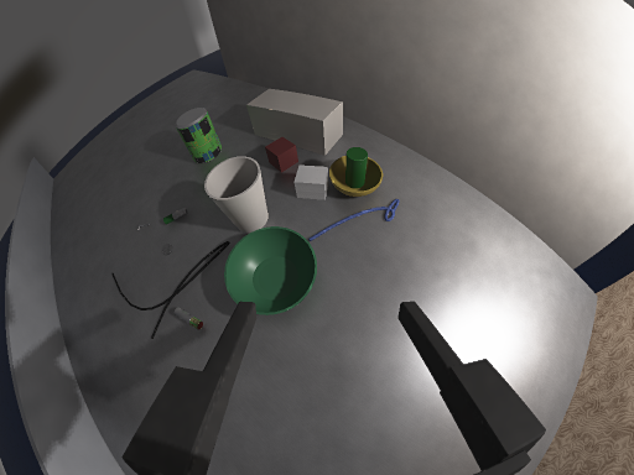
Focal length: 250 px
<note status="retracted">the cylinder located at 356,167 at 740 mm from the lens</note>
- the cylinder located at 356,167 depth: 380 mm
